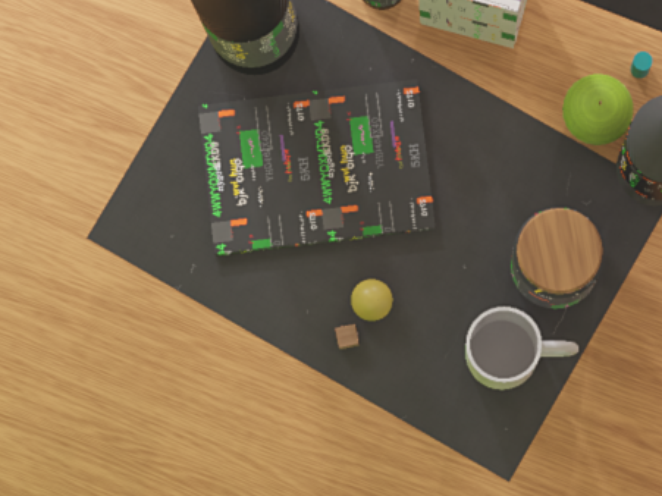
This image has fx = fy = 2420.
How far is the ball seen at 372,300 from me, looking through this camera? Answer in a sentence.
The distance between the lens and the ball seen at 372,300 is 232 cm.
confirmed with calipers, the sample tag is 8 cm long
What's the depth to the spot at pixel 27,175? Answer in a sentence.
The depth at the spot at pixel 27,175 is 239 cm.
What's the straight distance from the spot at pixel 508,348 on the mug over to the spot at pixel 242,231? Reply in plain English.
Straight-line distance, the spot at pixel 508,348 on the mug to the spot at pixel 242,231: 28 cm.
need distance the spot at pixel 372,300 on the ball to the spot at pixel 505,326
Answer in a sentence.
A straight line from the spot at pixel 372,300 on the ball to the spot at pixel 505,326 would be 14 cm long.
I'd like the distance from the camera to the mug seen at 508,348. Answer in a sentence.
The distance from the camera to the mug seen at 508,348 is 234 cm.
